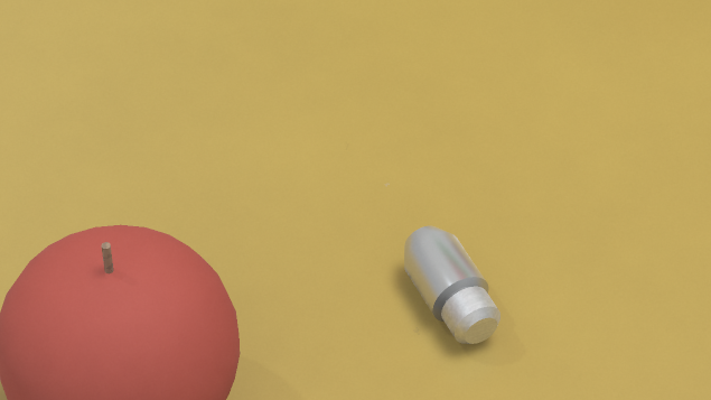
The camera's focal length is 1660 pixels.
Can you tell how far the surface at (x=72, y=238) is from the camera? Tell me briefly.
The camera is 19 in from the surface at (x=72, y=238).
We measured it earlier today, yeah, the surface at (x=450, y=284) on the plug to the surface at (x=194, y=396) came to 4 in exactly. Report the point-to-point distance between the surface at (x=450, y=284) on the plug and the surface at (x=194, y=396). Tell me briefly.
That's given as 4 in.
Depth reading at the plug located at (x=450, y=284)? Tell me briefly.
It's 21 in away.
